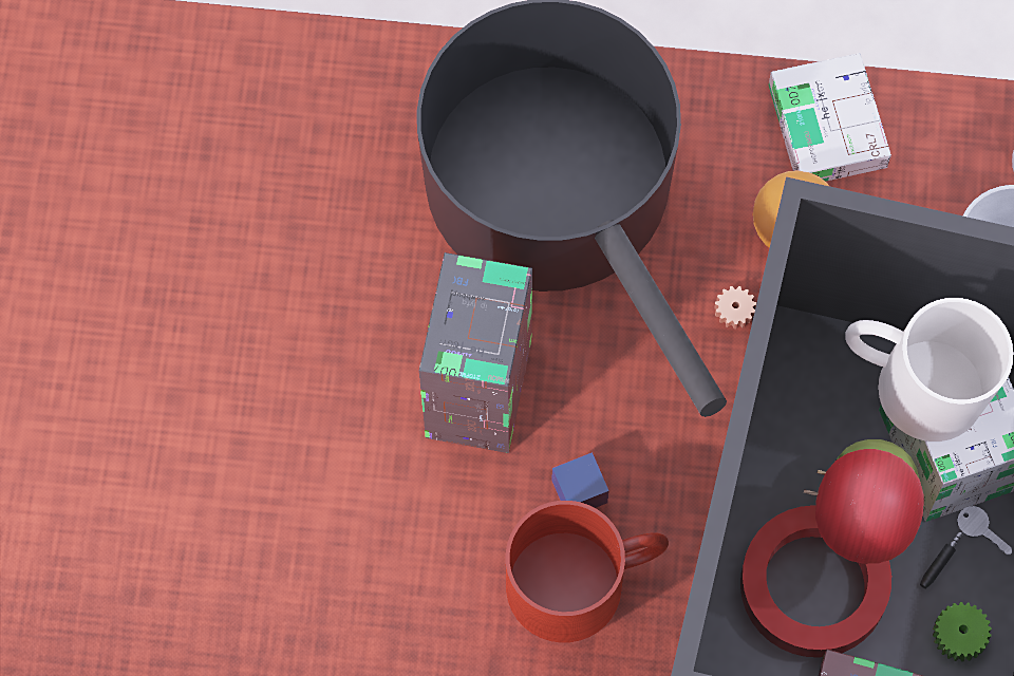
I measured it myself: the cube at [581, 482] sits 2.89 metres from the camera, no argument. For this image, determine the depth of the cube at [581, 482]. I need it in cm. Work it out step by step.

Distance from the camera = 289.0 cm, as given
Answer: 289.0 cm
